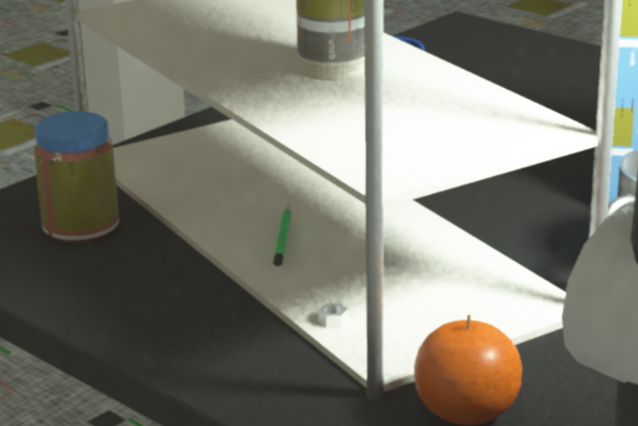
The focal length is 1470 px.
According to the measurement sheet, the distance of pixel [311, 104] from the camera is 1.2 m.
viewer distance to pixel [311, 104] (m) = 1.2
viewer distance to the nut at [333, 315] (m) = 1.17
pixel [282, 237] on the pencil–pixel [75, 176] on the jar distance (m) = 0.19
